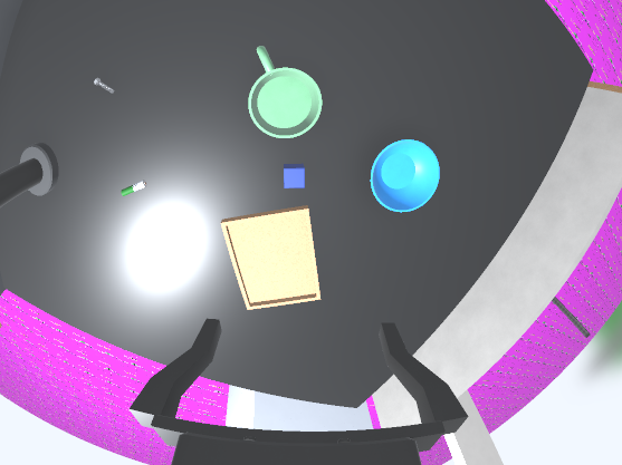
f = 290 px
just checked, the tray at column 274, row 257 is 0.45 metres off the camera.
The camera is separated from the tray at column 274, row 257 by 0.45 metres.
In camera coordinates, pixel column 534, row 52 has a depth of 0.33 metres.
